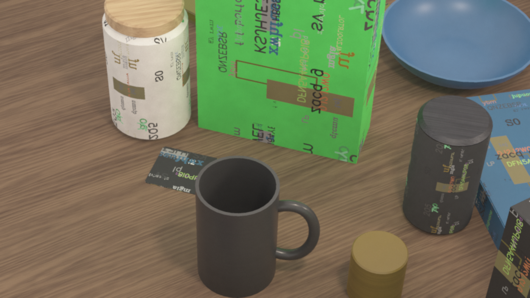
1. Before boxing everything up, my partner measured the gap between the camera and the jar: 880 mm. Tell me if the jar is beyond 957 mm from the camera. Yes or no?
no
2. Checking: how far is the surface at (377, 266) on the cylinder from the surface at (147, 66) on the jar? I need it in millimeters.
262 mm
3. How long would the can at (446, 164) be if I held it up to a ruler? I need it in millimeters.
119 mm
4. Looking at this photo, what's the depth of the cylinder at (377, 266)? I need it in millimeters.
781 mm
